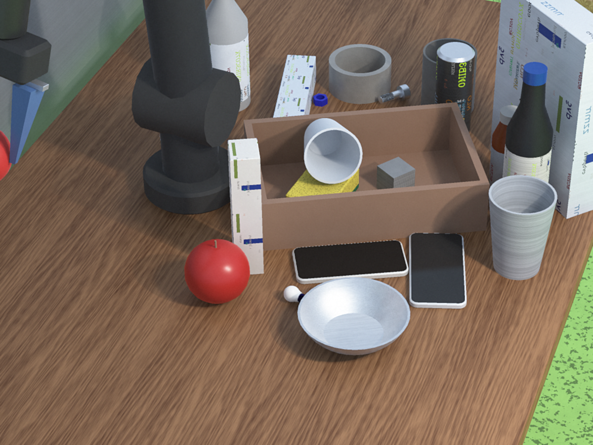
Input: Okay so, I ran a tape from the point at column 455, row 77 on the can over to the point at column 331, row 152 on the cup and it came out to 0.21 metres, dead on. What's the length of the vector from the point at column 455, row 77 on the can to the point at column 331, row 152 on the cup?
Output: 0.21 metres.
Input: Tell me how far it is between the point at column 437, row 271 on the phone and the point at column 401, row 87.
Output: About 0.43 metres.
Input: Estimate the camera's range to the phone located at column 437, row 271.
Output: About 2.04 metres.
